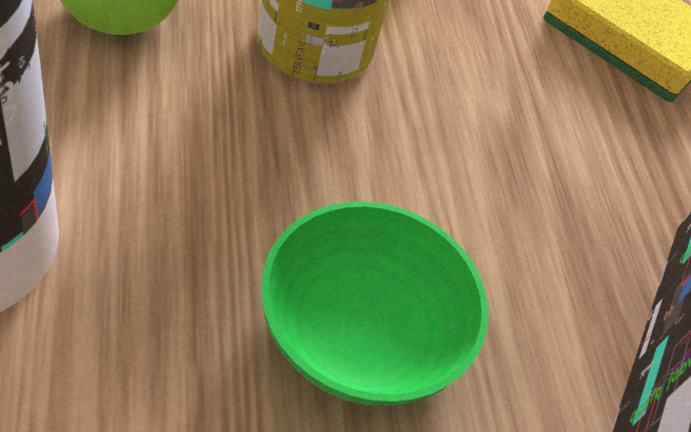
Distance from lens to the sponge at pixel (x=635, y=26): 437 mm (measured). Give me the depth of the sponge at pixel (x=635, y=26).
437 mm.
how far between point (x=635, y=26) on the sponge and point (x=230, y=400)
Straight line: 272 mm.
